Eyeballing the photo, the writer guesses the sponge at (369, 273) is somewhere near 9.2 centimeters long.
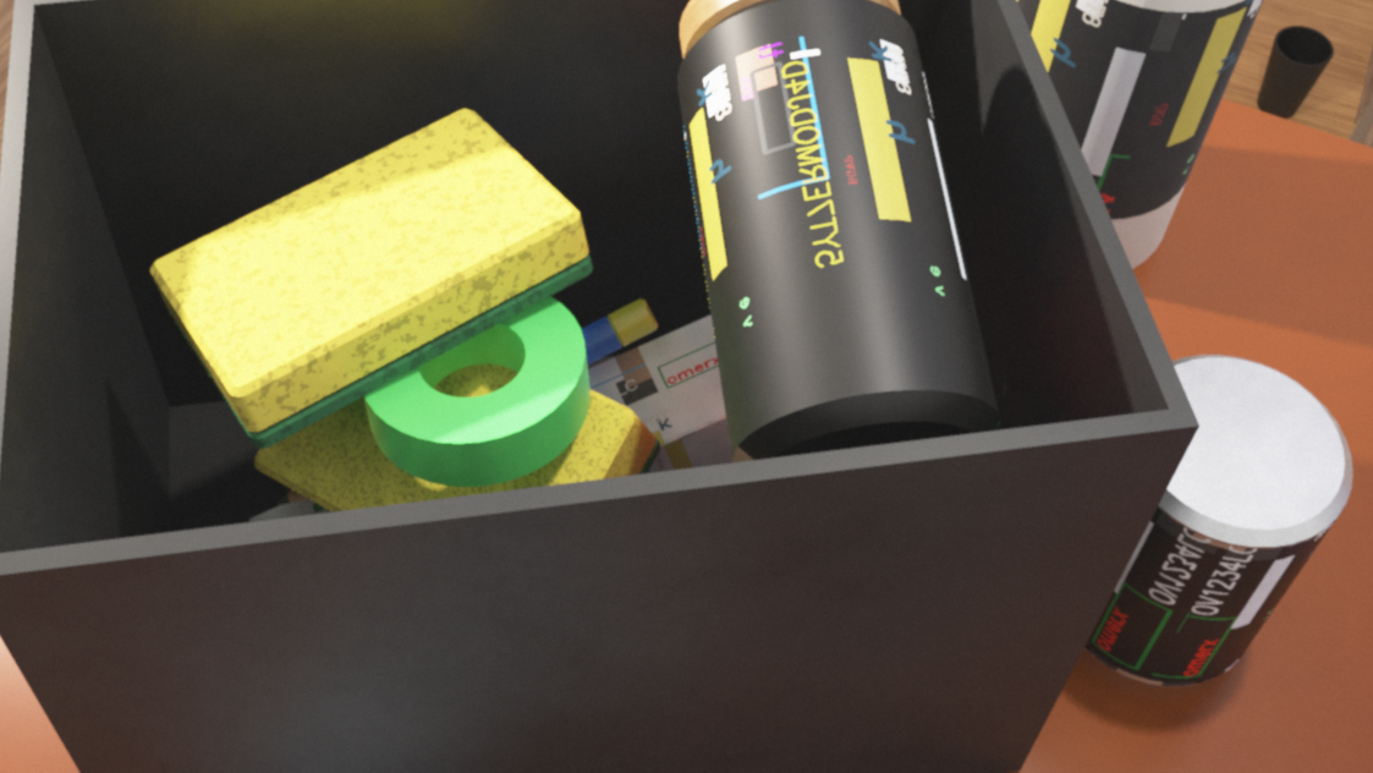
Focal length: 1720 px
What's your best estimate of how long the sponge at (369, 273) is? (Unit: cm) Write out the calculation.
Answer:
Distance from the camera ≈ 50.4 cm
Edges: (199, 361), (542, 176)
Span in pixels = √((542 − 199)² + (361 − 176)²) = 390 px
Actual span = distance from the camera × span in pixels ÷ focal length = 50.4 × 390 ÷ 1720 = 11.4 cm
